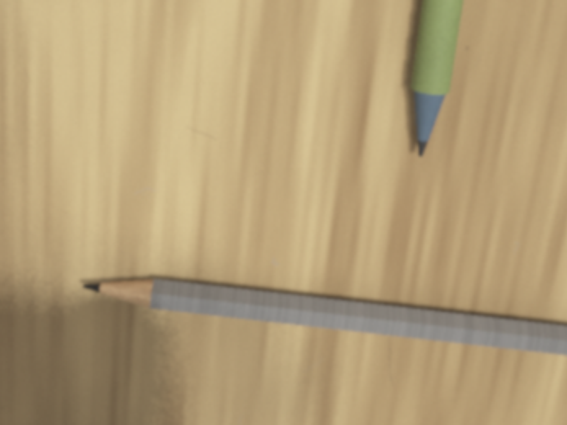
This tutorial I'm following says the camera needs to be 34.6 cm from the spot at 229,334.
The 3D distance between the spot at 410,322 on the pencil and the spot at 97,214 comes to 7.2 cm.
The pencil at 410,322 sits 20.5 cm from the camera.
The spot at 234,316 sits 20.4 cm from the camera.
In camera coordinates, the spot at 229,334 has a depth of 21.3 cm.
